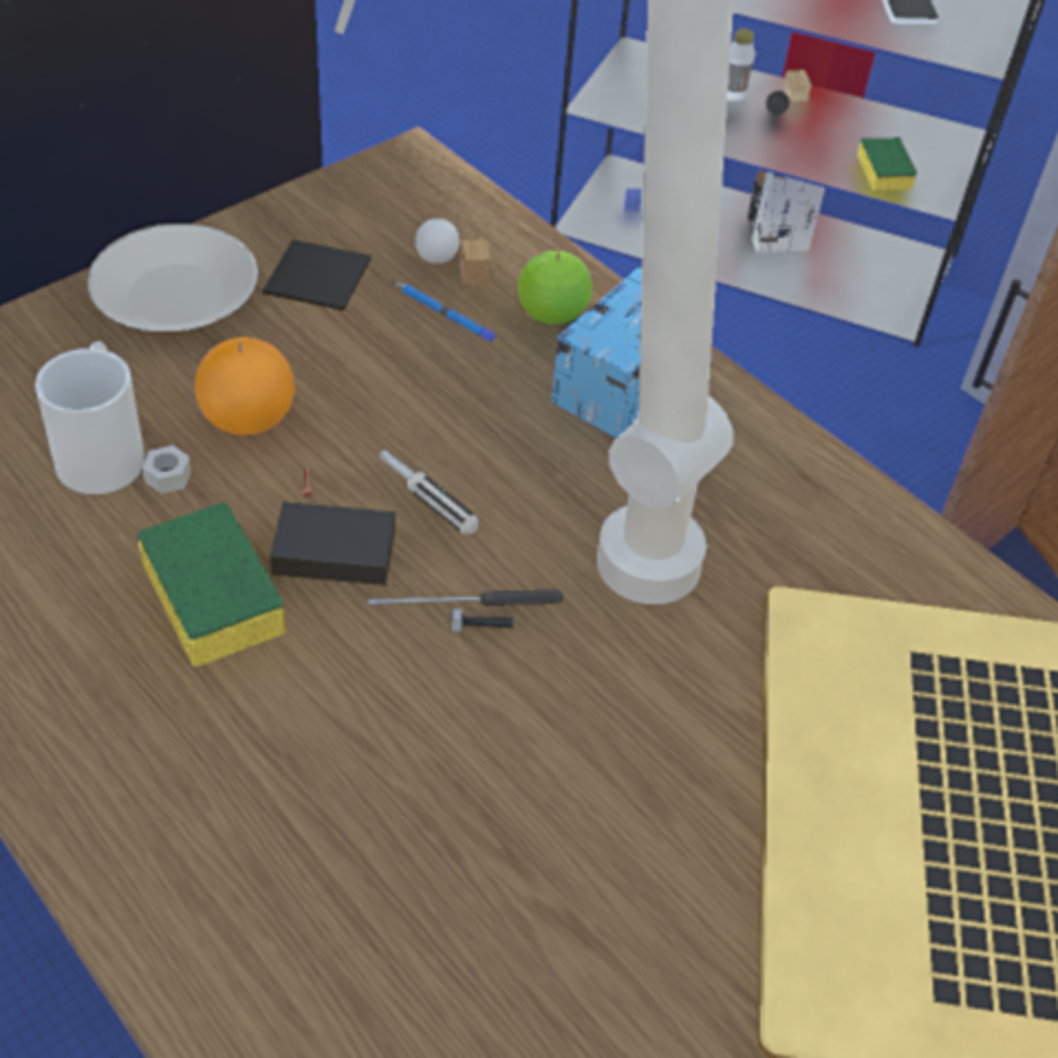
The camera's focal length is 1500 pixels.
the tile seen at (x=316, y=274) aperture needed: 7 cm
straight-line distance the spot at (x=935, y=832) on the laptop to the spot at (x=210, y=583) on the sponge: 51 cm
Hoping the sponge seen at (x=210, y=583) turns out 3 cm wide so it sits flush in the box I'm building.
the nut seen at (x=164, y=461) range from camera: 119 cm
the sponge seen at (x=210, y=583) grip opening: 7 cm
